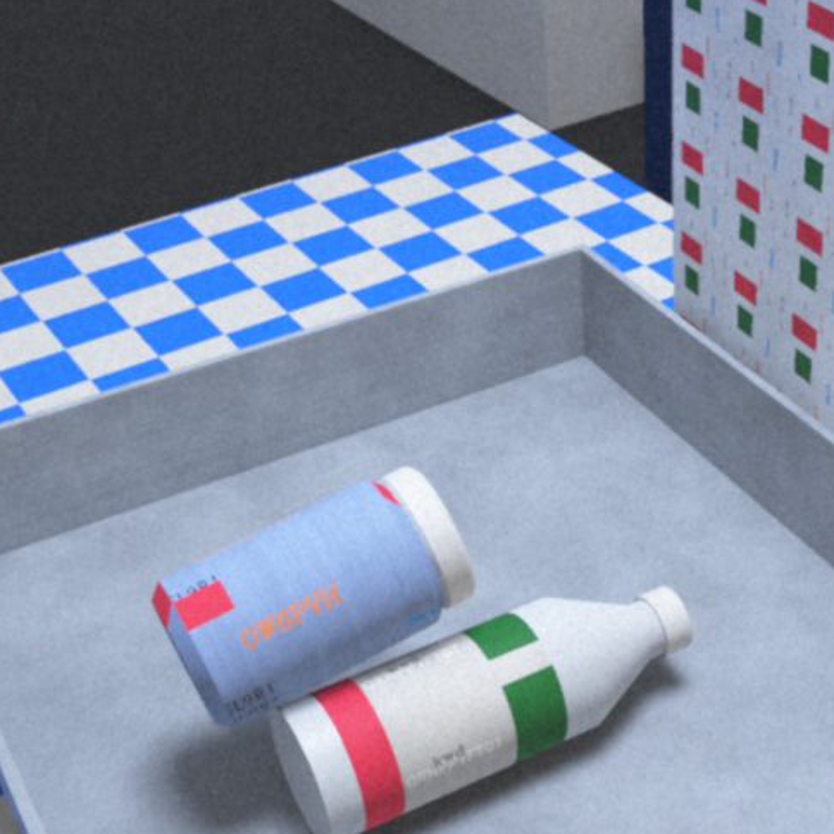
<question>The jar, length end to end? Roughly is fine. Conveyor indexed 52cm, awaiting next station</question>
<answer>12cm</answer>
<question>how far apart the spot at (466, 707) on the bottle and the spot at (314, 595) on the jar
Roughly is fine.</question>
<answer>8cm</answer>
